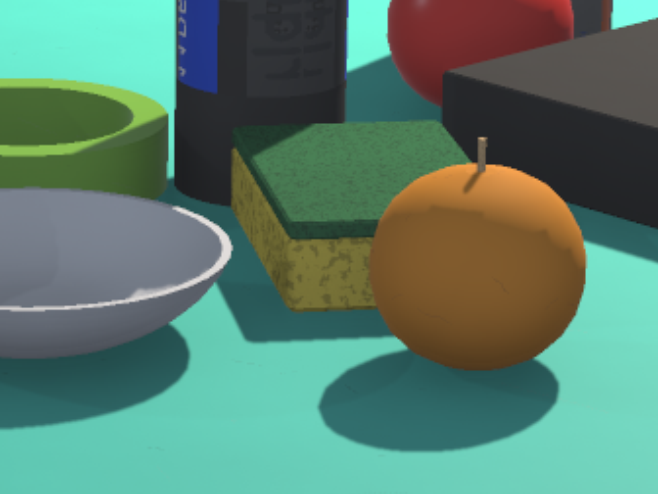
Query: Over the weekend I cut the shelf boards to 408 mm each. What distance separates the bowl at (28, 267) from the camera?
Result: 1240 mm.
